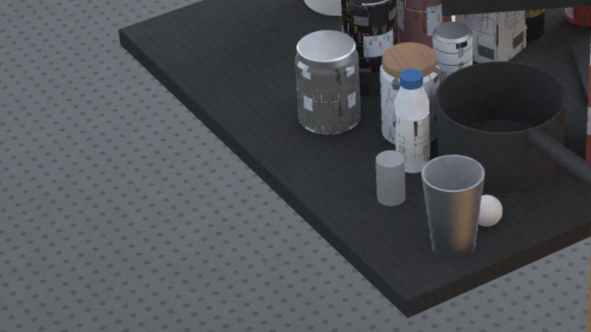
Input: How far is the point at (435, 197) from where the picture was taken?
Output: 2.35 metres
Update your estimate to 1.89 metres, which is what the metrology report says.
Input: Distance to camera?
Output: 1.89 metres
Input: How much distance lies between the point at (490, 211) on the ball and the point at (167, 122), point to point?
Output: 1.27 metres
